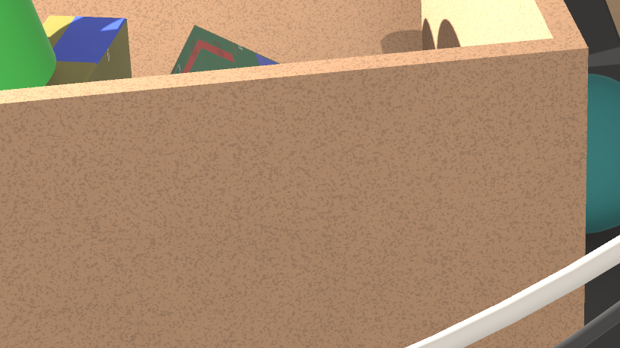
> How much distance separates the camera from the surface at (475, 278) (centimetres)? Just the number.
68.9
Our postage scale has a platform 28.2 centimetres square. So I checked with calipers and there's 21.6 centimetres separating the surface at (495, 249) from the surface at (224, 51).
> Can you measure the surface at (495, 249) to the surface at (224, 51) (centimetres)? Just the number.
21.6
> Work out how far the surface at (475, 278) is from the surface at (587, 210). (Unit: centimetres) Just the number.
26.8
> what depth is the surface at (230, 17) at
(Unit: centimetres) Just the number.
95.4
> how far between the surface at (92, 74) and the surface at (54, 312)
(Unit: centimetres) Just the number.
19.8
